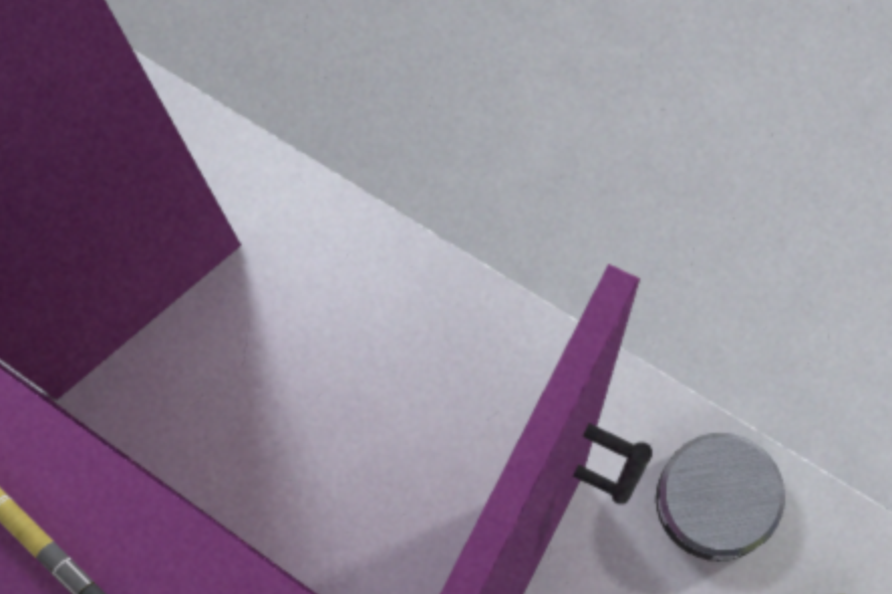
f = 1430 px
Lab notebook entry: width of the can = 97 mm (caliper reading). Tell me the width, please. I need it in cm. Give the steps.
Physical size ≈ 9.7 cm (as stated)
So the width is 9.7 cm.
